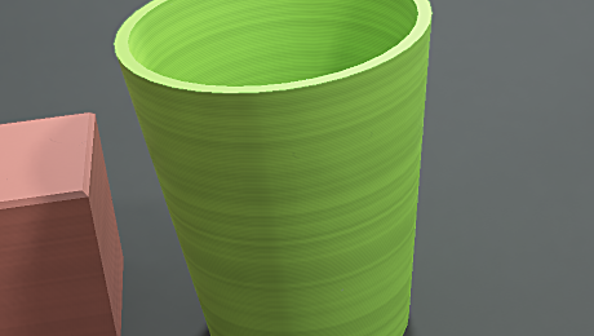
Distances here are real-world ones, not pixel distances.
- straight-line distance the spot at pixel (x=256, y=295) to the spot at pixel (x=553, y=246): 9.5cm.
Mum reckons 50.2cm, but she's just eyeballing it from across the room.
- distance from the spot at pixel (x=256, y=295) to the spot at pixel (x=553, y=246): 9.5cm.
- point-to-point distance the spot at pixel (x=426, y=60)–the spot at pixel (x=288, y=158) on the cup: 4.1cm.
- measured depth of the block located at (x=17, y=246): 32.9cm.
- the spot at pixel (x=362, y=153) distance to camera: 29.6cm.
